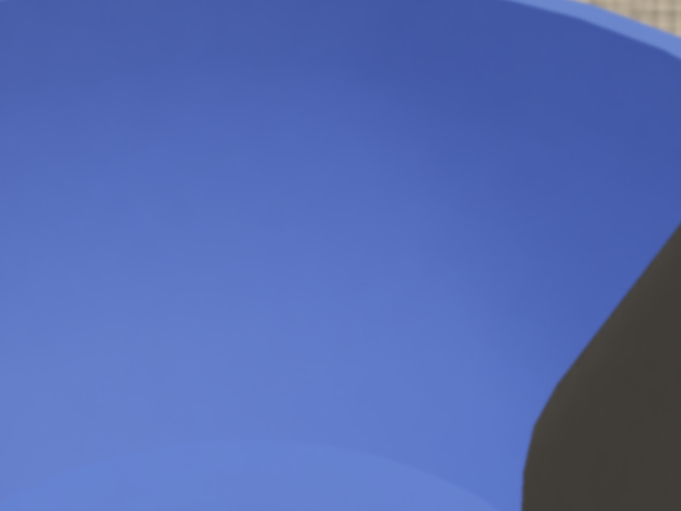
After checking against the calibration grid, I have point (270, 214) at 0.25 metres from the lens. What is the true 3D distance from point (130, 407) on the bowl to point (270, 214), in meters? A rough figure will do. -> 0.02
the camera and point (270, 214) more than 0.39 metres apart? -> no
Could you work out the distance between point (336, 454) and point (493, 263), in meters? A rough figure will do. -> 0.02
